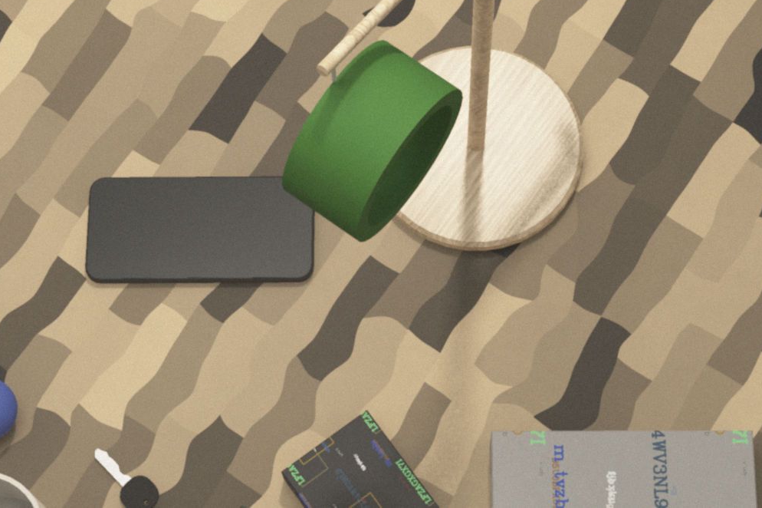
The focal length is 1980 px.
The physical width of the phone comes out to 7.7 cm.
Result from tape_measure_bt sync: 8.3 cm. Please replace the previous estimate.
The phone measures 8.3 cm across.
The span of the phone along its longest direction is 17 cm.
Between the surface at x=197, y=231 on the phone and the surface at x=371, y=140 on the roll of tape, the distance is 45 cm.
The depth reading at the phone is 149.2 cm.
